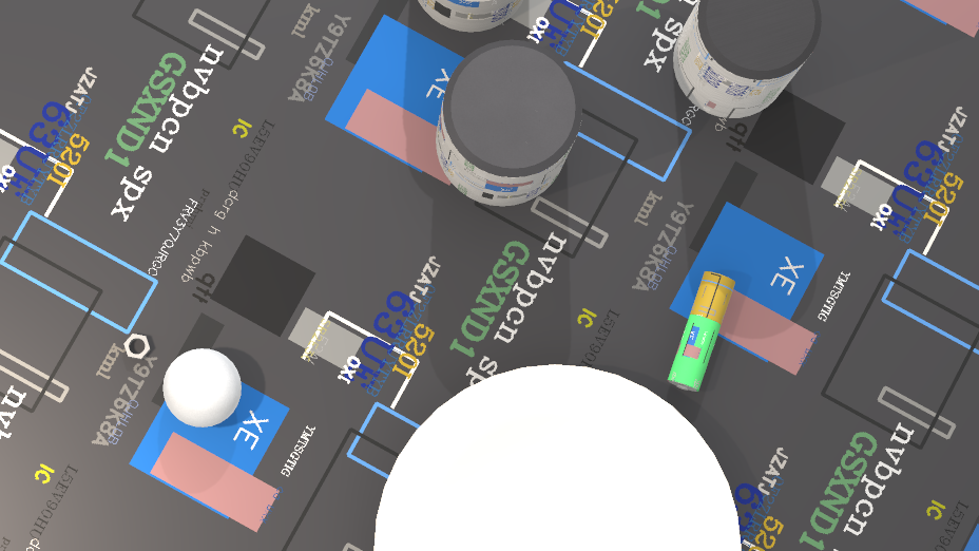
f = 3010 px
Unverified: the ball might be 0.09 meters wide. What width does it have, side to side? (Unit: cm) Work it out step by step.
Depth ≈ 163.2 cm
Edge pixels: (174, 415), (229, 360)
Apparent span = √((229 − 174)² + (415 − 360)²) = 78 px
Physical span = depth × apparent span ÷ focal length = 163.2 × 78 ÷ 3010 = 4.2 cm
